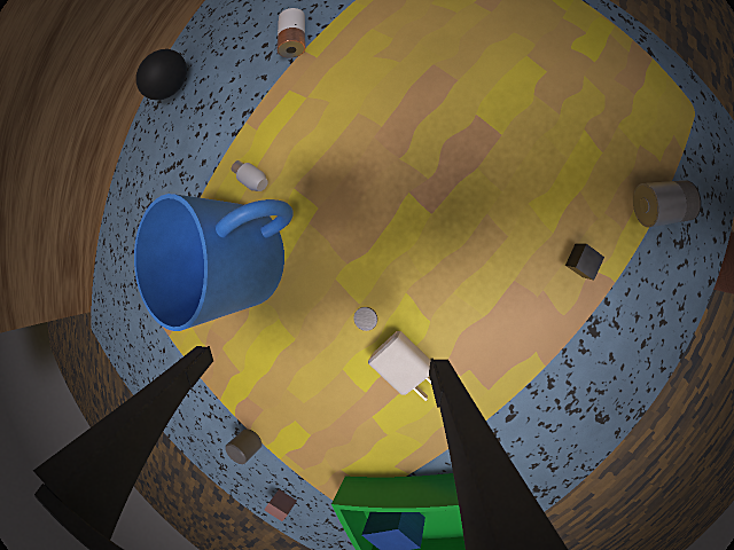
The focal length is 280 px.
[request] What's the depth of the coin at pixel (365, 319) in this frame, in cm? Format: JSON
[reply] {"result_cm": 20.8}
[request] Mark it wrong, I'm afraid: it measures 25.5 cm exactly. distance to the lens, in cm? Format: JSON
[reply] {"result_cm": 25.5}
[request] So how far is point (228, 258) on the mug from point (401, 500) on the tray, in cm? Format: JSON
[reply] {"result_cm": 28.9}
